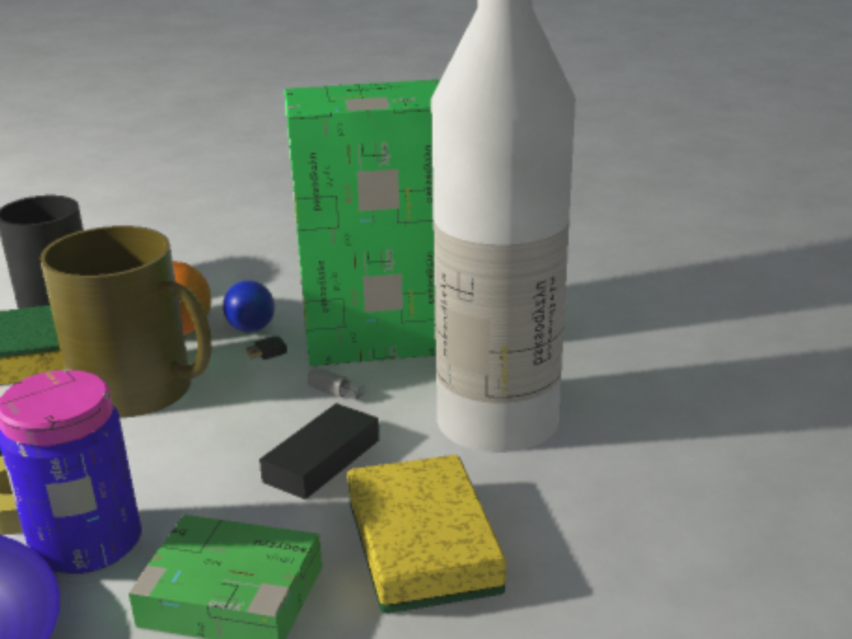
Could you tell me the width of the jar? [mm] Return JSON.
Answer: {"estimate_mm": 65}
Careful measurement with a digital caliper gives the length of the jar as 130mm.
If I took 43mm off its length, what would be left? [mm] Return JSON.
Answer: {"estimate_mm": 87}
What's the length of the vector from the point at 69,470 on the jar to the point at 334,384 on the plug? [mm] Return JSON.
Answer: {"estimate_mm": 270}
